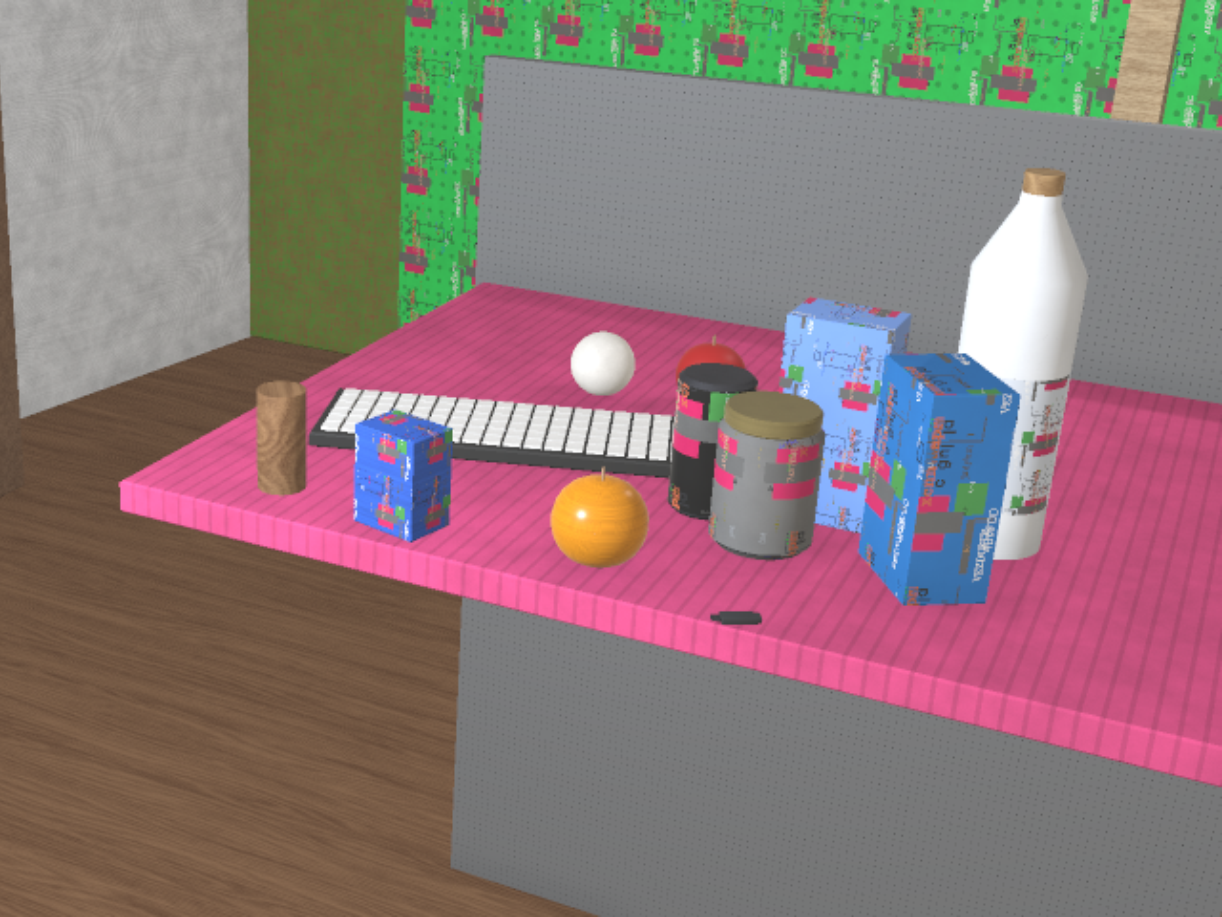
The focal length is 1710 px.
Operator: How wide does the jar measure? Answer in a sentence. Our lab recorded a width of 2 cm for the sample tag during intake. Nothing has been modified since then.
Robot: The physical width of the jar comes out to 8 cm.
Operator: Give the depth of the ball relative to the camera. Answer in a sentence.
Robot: The camera is separated from the ball by 171 cm.
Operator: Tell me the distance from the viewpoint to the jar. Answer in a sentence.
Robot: The jar has a depth from the camera of 136 cm.
